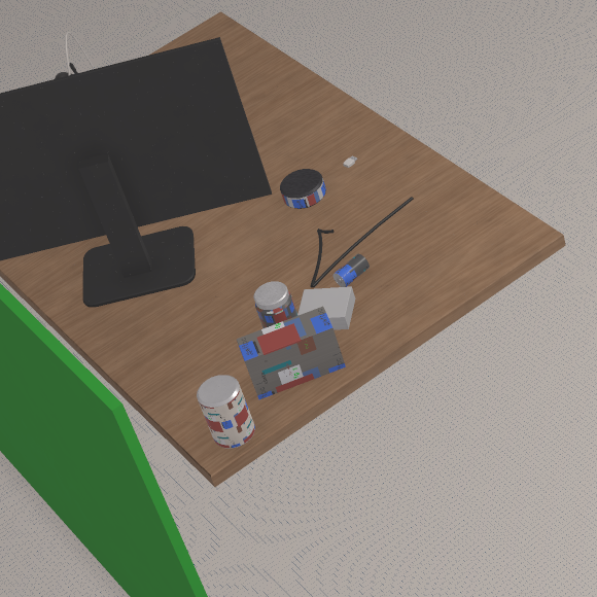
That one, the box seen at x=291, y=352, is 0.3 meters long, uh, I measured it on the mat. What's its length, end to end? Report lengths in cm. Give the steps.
Real span = 30.0 cm (given)
There's nothing to calculate: the length is 30.0 cm.
